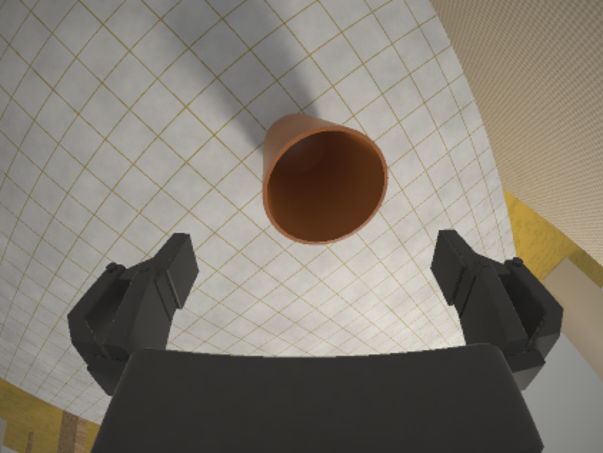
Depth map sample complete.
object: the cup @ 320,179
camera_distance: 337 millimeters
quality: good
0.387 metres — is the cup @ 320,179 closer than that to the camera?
yes
